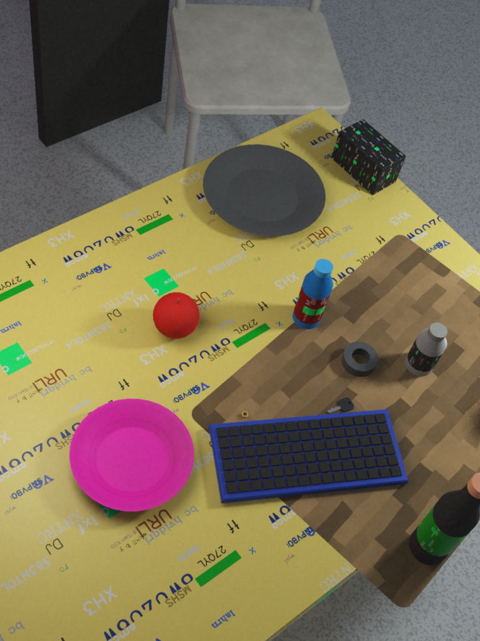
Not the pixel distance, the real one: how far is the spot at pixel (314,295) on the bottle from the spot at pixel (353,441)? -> 0.25 m
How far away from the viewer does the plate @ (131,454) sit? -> 1.35 m
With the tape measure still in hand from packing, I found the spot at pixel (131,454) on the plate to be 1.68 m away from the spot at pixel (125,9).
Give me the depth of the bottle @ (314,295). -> 1.58 m
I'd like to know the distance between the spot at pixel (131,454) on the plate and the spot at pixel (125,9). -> 1.68 m
